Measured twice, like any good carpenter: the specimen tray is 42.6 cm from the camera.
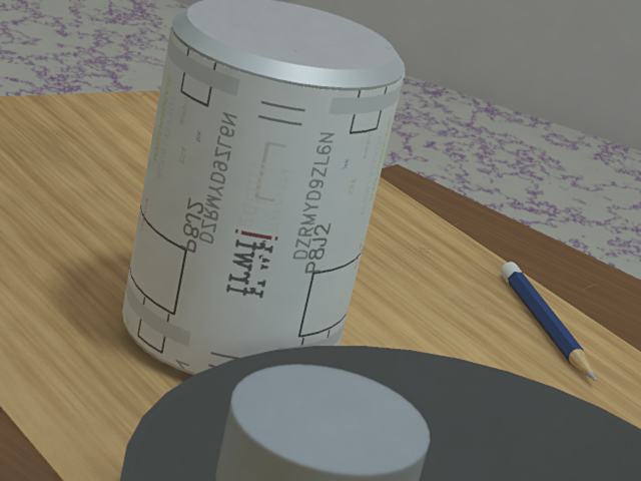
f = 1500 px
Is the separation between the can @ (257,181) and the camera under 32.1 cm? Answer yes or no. no
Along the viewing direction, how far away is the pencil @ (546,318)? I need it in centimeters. 56.4 cm
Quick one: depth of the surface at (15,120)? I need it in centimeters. 65.1 cm
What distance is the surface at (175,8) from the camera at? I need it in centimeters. 414 cm
